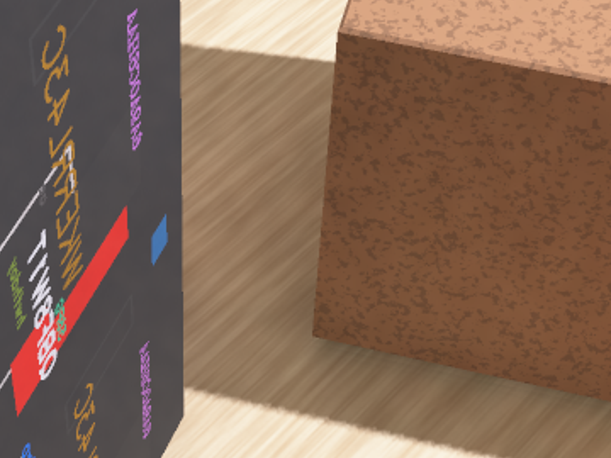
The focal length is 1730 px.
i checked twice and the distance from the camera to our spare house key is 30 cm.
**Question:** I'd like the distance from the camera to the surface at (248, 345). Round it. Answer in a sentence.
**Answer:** Along the camera's viewing axis, the surface at (248, 345) is 39 cm out.

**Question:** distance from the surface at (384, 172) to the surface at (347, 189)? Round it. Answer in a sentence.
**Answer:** Going straight from the surface at (384, 172) to the surface at (347, 189) covers 1 cm.

